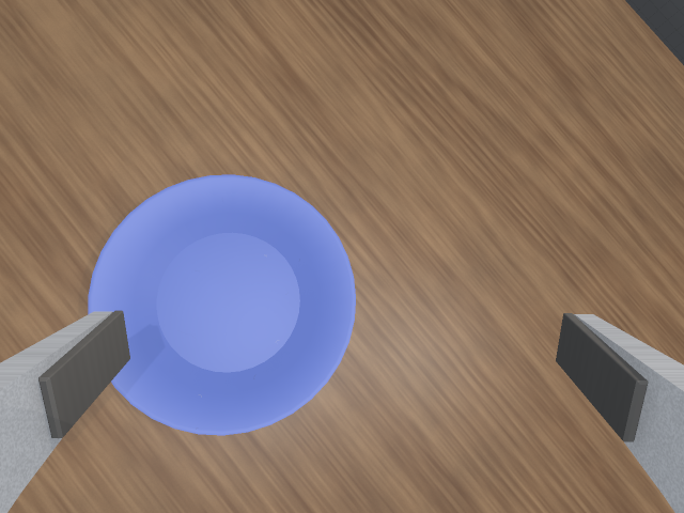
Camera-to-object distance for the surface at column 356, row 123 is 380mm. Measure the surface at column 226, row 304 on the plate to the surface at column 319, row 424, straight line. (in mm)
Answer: 109
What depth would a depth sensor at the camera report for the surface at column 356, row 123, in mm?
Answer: 380
